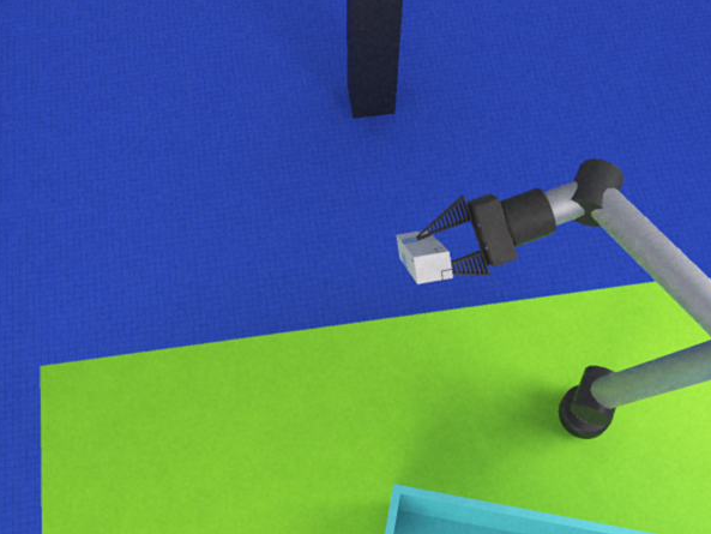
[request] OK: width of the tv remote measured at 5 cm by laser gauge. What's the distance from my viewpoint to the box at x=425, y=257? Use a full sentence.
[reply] The box at x=425, y=257 has a depth from the camera of 125 cm.
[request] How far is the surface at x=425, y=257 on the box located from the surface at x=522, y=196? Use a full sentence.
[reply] The surface at x=425, y=257 on the box and the surface at x=522, y=196 are 18 cm apart.
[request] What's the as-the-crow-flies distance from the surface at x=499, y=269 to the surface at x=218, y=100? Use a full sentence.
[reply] Going straight from the surface at x=499, y=269 to the surface at x=218, y=100 covers 90 cm.
